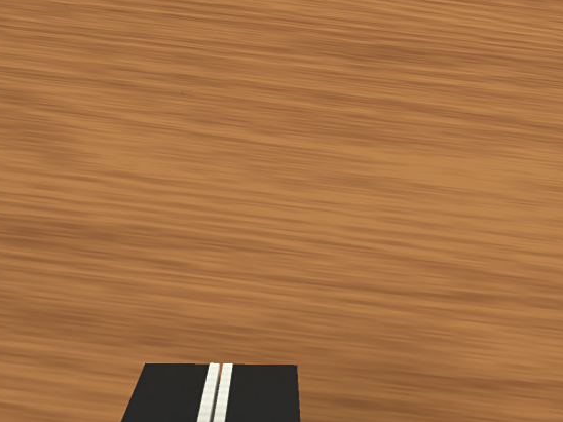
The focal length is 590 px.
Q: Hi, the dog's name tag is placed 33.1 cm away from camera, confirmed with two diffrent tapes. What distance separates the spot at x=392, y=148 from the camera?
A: Around 17.8 cm.
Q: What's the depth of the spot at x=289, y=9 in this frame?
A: Around 21.5 cm.
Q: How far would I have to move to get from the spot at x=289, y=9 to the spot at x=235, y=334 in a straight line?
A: Around 12.9 cm.
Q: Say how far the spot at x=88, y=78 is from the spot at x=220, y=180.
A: Around 5.8 cm.
